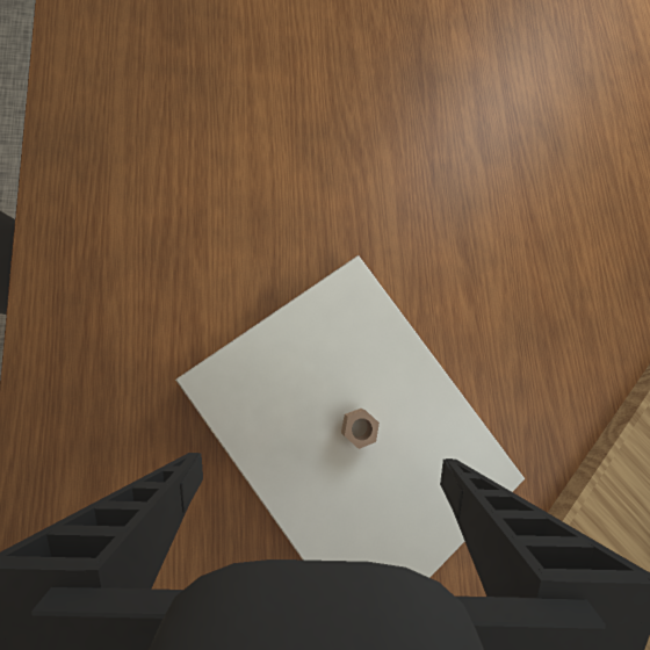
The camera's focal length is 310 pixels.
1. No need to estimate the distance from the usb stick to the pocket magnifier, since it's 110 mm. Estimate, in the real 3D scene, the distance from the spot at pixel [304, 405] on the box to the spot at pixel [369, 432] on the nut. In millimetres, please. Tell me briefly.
Roughly 42 mm in a straight line.
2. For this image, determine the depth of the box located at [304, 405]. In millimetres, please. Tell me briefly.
About 185 mm.
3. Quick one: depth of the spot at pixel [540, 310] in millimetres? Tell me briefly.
Estimated at 245 mm.
